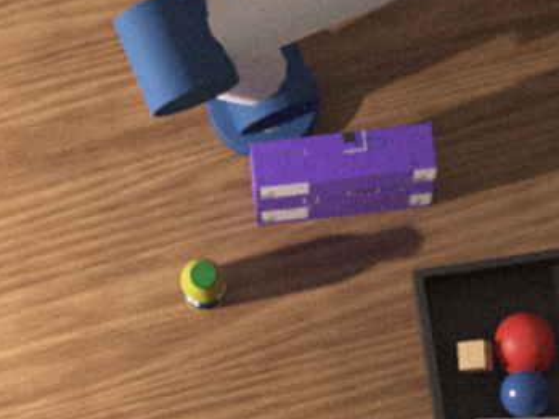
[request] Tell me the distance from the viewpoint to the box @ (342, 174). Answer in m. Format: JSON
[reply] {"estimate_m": 4.78}
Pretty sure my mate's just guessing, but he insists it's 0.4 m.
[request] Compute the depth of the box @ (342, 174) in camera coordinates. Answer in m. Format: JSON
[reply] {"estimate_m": 4.78}
